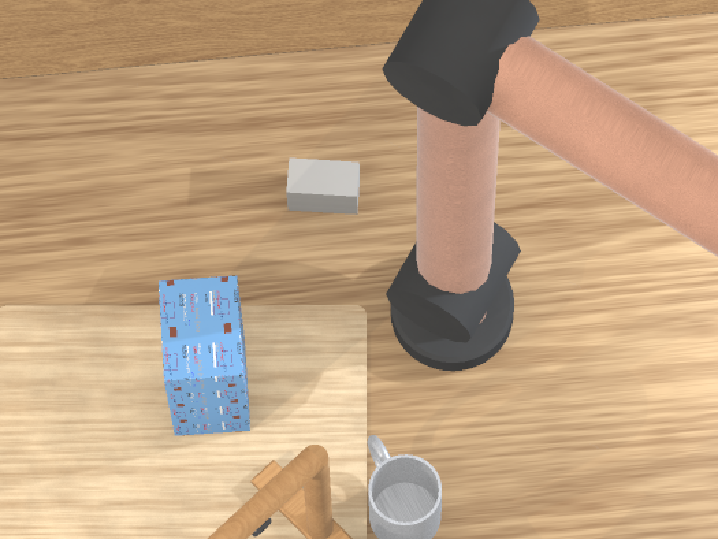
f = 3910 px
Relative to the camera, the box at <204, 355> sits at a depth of 3.59 m.
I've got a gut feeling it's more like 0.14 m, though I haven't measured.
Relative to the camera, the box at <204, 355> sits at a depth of 3.59 m.
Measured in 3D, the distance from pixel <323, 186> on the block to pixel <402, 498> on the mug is 0.31 m.
